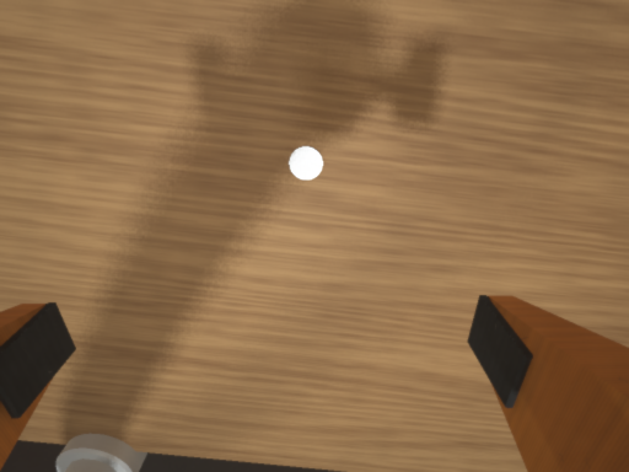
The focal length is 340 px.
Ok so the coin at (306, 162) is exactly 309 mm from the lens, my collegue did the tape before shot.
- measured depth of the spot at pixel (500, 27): 262 mm
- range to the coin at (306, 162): 309 mm
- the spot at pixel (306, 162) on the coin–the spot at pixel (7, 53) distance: 264 mm
